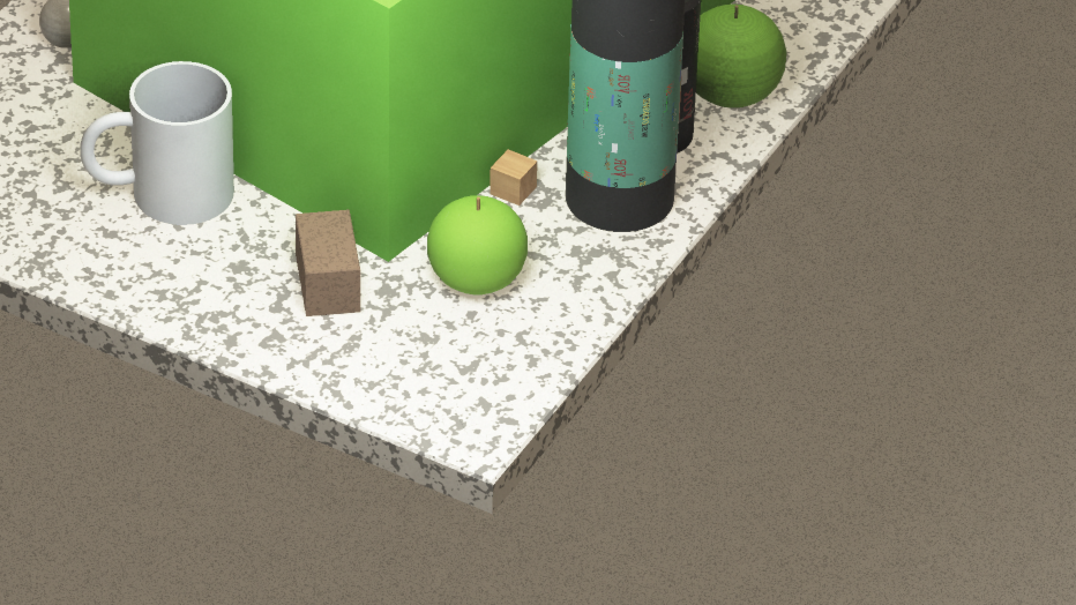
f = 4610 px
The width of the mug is 0.1m.
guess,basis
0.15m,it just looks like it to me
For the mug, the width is 0.1m.
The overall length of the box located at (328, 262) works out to 0.07m.
